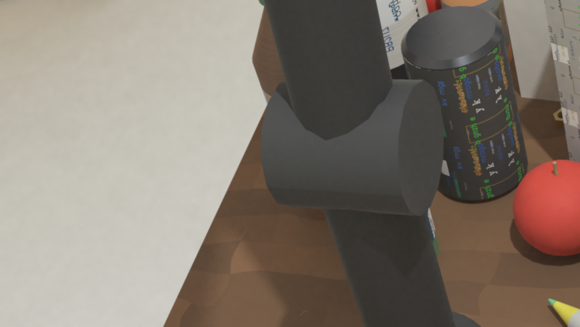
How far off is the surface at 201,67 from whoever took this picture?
2206 mm.

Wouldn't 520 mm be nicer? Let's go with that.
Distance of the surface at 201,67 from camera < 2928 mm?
Yes.

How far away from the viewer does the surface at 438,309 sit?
627 mm.

